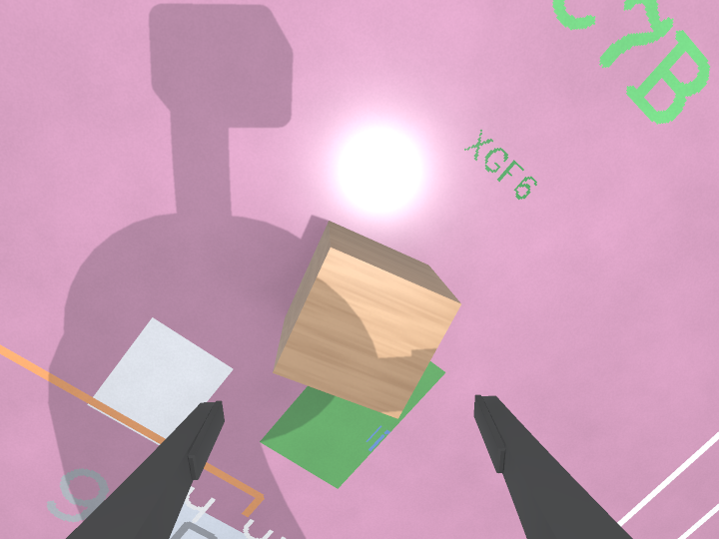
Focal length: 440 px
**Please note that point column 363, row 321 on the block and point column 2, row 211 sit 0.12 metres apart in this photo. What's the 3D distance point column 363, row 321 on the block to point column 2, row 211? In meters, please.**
0.12

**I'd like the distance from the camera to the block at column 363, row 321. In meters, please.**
0.117

